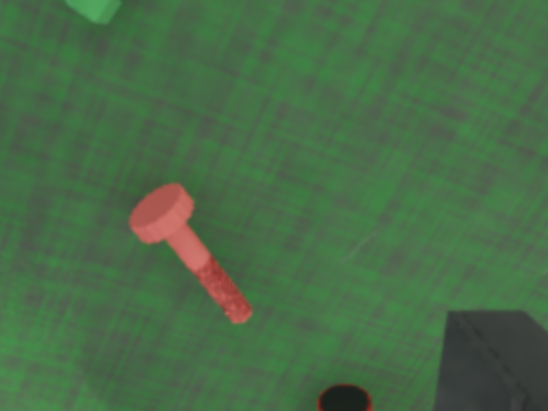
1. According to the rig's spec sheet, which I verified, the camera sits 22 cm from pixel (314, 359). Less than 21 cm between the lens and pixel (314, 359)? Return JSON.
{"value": false}
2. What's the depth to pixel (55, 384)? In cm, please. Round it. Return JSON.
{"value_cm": 20}
